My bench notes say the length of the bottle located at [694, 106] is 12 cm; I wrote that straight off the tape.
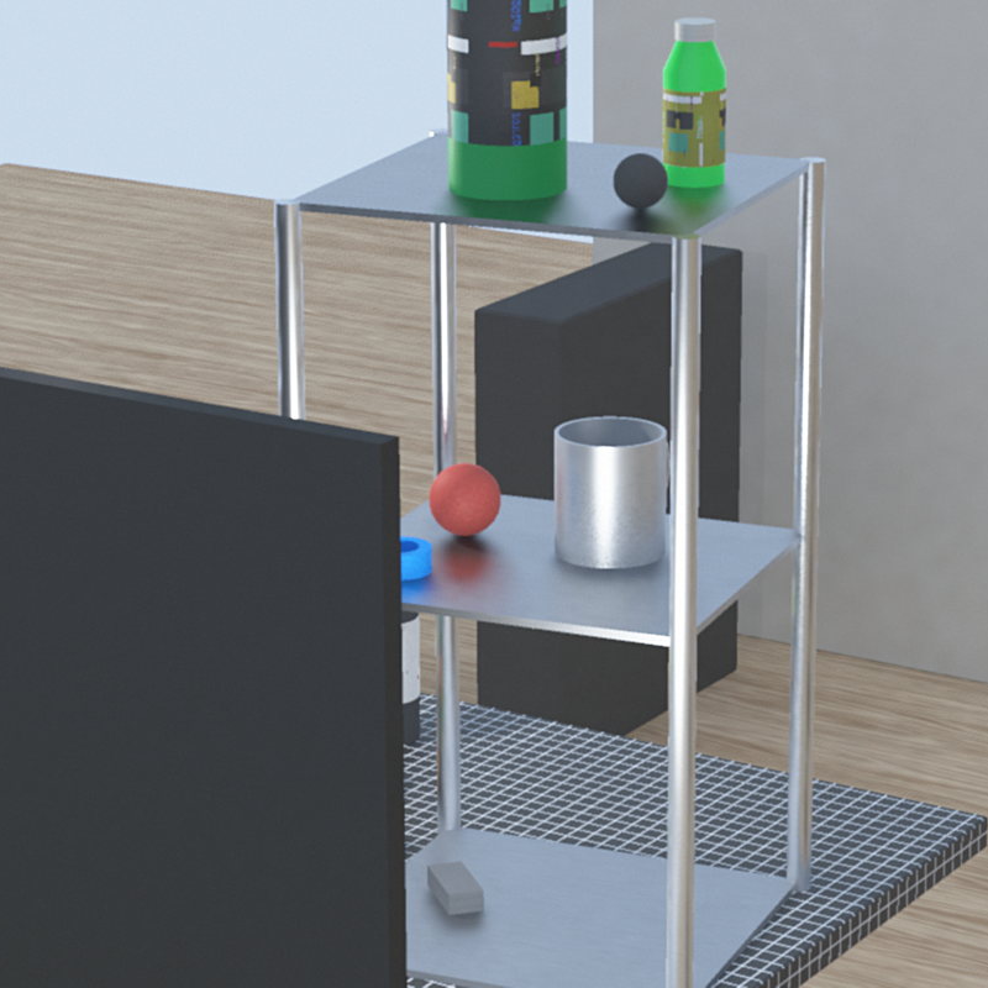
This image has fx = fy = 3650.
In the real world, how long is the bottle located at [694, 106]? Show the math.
True size = 12.0 cm (given)
There's nothing to calculate: the length is 12.0 cm.
